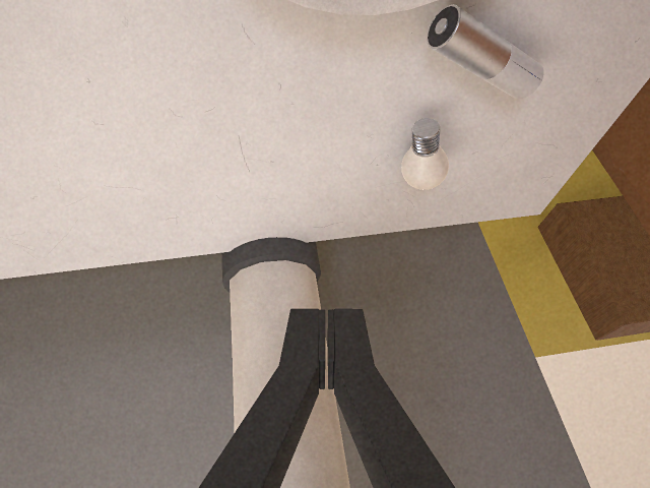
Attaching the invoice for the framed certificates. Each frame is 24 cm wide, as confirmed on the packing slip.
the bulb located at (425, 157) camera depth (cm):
25.9
